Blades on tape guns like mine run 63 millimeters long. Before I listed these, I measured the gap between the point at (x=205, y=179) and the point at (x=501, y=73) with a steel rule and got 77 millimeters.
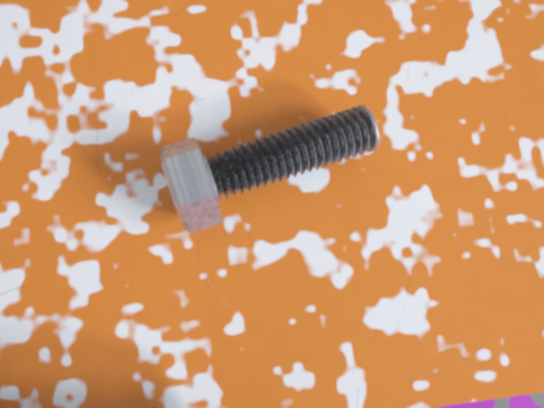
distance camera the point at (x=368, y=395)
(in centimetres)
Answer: 10.6 cm.
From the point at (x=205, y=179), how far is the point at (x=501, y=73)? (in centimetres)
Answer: 7.7 cm.
